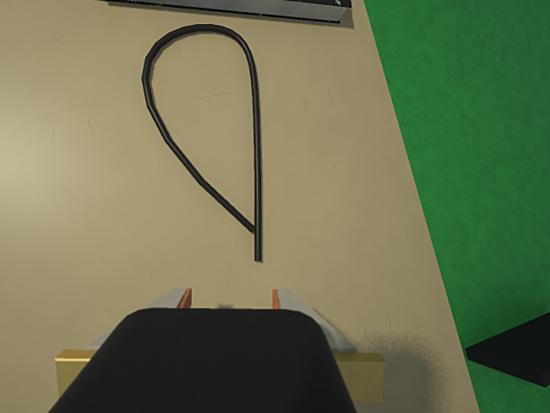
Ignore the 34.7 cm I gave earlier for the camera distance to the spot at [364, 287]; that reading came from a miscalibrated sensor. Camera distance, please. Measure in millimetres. 260 mm
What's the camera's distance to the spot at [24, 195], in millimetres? 190 mm
